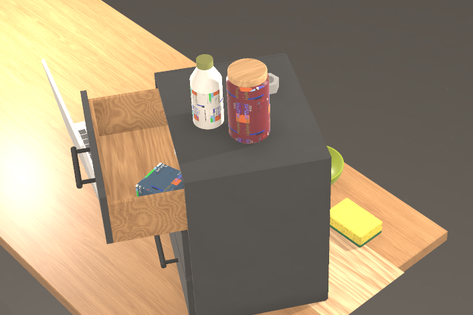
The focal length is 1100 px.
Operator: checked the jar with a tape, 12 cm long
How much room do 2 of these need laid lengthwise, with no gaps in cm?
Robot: 24 cm.
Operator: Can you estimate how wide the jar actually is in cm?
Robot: 6 cm.
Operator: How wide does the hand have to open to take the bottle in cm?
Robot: 4 cm.
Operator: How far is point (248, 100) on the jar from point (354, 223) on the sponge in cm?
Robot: 40 cm.
